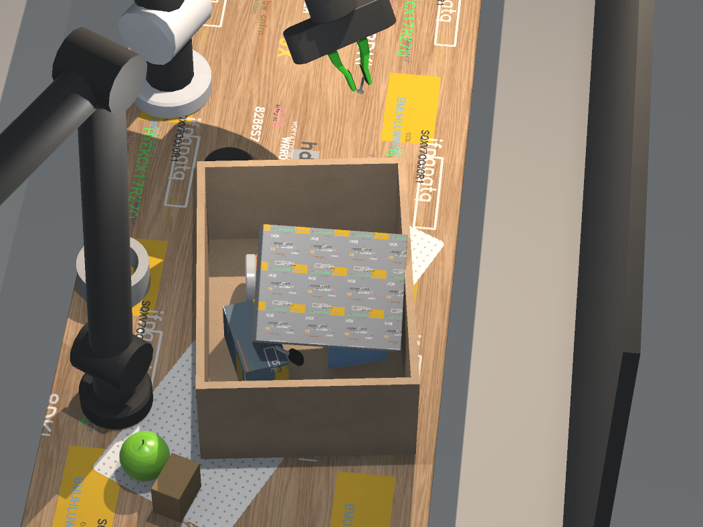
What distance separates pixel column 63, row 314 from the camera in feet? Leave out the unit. 14.2
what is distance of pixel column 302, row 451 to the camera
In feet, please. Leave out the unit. 11
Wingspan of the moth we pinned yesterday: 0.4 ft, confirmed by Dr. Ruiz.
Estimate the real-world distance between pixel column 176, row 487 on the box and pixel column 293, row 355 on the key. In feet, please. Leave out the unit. 0.9
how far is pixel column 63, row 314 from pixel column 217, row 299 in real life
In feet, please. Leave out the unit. 2.9
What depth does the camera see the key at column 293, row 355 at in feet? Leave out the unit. 11.1
